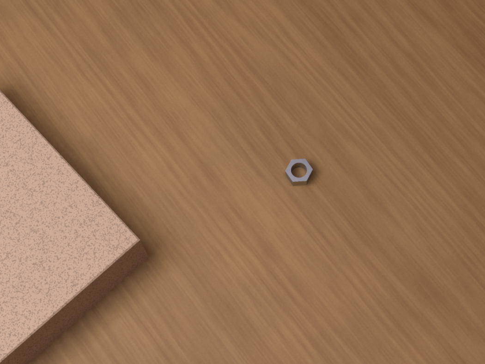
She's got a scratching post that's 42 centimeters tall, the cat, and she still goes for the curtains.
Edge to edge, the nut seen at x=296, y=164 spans 1.4 centimeters.
